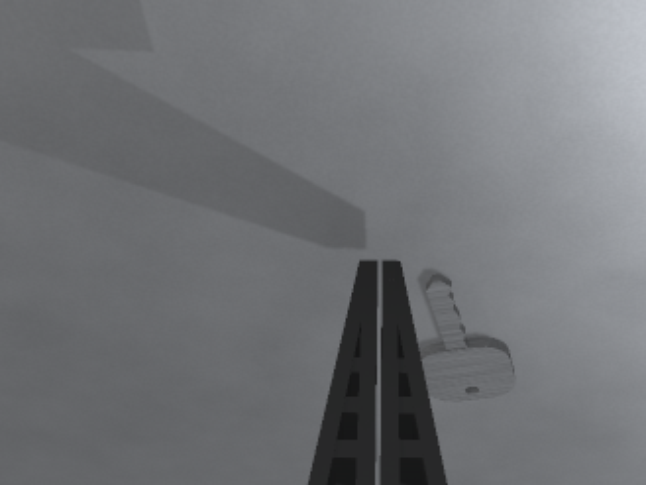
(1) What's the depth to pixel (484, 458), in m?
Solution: 0.227
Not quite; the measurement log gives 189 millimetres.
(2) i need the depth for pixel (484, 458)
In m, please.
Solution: 0.189
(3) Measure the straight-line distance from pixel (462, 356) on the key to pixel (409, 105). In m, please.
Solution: 0.066
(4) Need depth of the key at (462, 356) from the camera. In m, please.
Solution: 0.15
